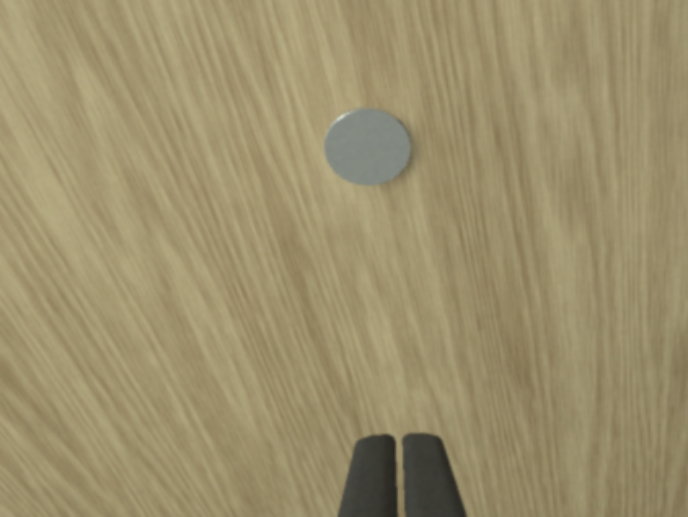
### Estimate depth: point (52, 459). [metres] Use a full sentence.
Seen from the camera, point (52, 459) lies at a depth of 0.283m.

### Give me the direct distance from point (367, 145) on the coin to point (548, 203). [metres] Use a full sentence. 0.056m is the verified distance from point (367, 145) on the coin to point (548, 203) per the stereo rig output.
The segment joining point (367, 145) on the coin and point (548, 203) has a length of 0.056m.

